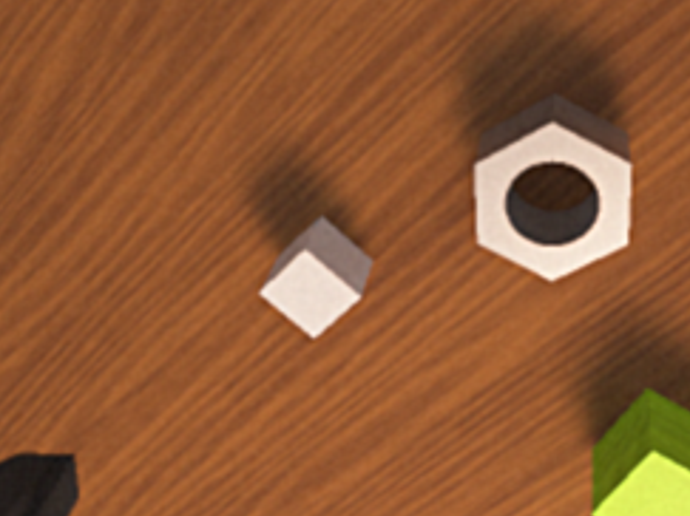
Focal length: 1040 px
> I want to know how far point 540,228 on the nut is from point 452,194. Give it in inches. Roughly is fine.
1in
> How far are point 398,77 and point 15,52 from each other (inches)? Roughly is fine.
4in
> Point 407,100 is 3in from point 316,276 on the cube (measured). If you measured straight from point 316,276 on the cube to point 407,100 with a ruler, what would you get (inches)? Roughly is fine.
3in
